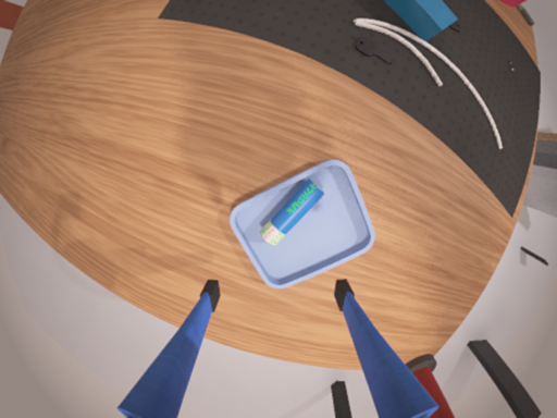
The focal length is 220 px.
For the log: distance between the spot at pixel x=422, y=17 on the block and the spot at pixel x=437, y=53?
50 mm
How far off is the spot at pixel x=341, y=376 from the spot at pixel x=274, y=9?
2305 mm
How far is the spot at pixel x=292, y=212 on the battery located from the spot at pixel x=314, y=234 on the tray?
44 mm
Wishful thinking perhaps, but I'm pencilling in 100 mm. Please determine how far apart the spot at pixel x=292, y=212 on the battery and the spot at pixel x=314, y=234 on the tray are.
44 mm
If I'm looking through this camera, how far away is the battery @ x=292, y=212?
196 mm
